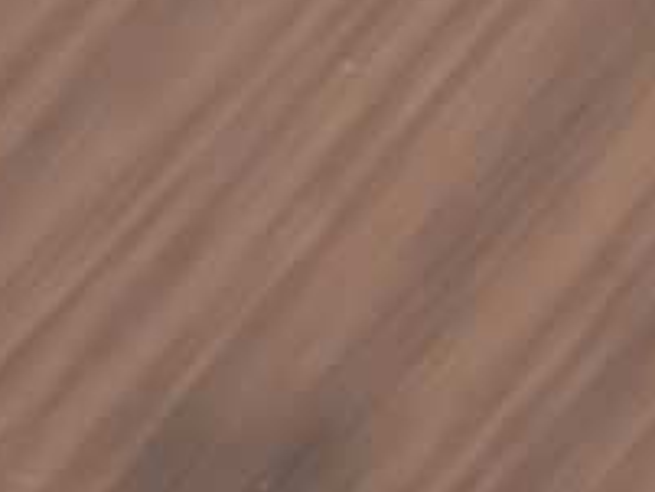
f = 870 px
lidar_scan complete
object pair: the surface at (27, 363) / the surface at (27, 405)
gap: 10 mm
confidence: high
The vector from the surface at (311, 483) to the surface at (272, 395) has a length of 25 mm.
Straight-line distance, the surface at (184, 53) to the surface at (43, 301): 66 mm.
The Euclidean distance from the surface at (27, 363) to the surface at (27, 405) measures 10 mm.
